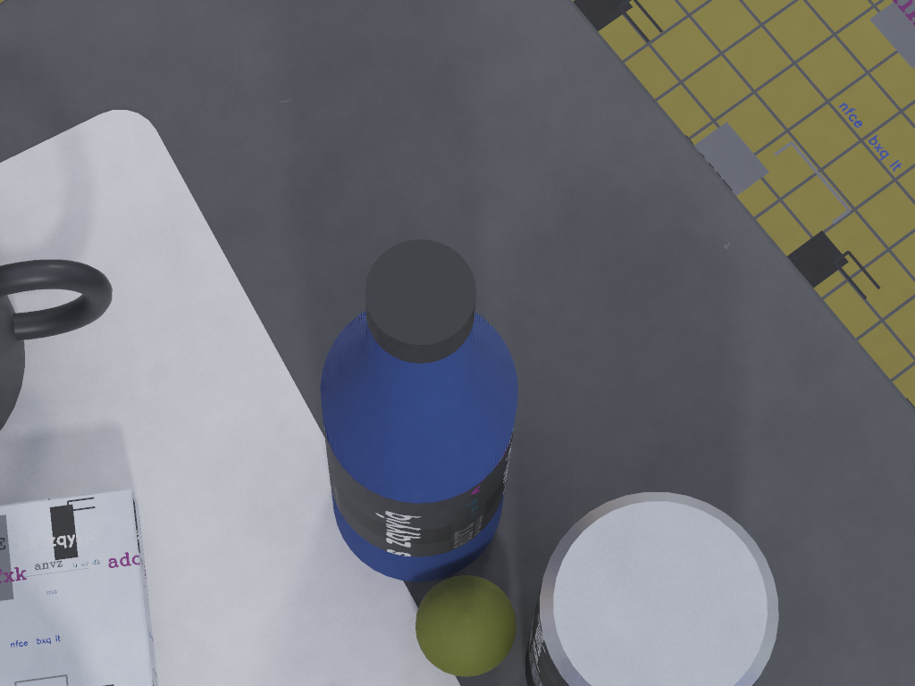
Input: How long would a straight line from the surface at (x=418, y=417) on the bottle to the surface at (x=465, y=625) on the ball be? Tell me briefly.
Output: About 142 mm apart.
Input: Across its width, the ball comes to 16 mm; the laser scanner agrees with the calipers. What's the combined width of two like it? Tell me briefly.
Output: Going by the figure you gave, it's 32 mm.
